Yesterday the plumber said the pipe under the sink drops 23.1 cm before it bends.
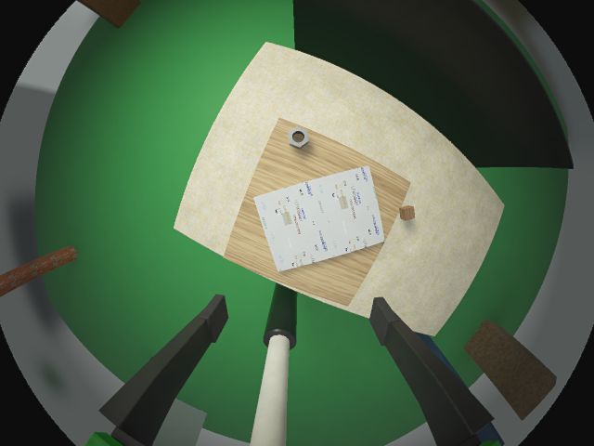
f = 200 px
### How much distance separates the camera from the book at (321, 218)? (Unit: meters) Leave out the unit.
0.398

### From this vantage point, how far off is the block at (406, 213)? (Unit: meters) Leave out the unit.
0.376

